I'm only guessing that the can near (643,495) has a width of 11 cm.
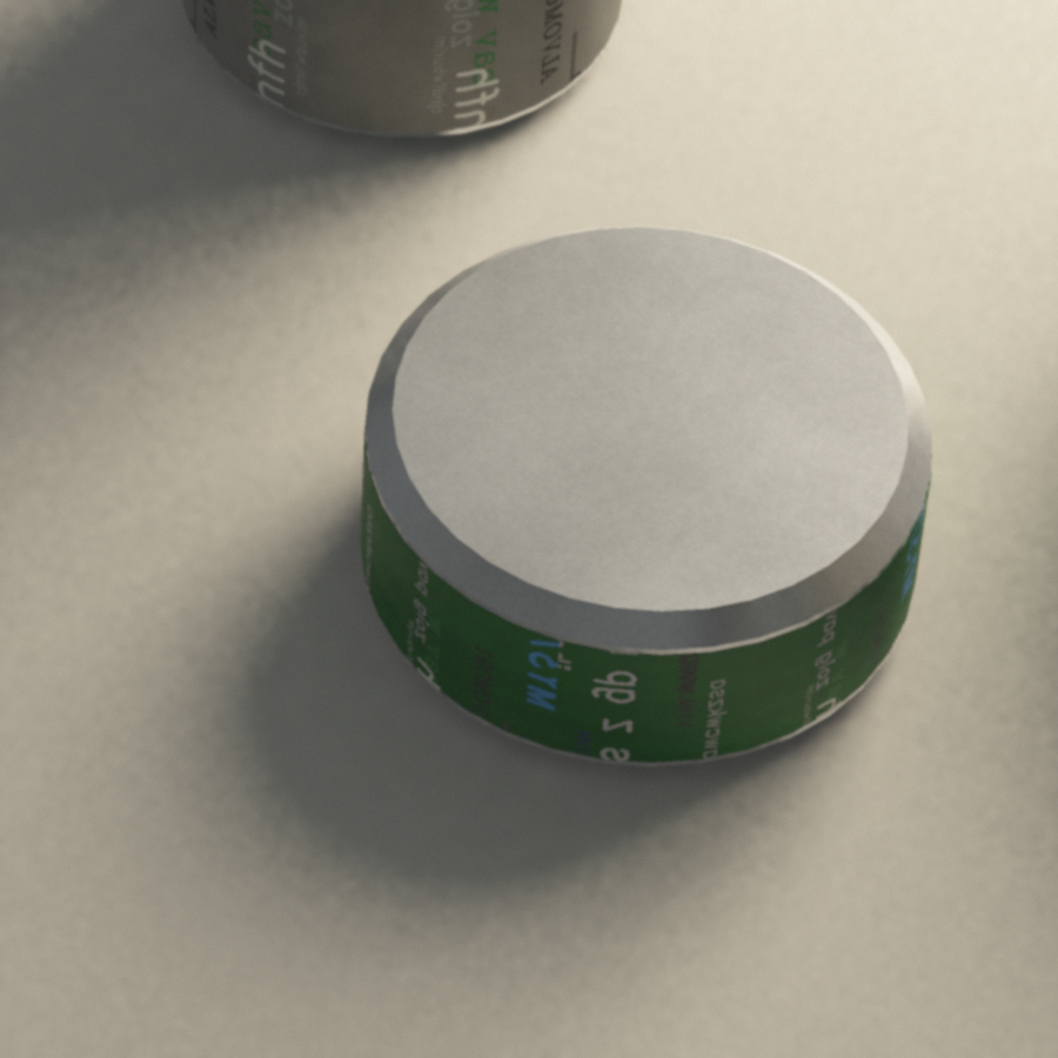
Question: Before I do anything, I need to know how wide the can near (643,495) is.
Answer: Roughly 8.4 cm.

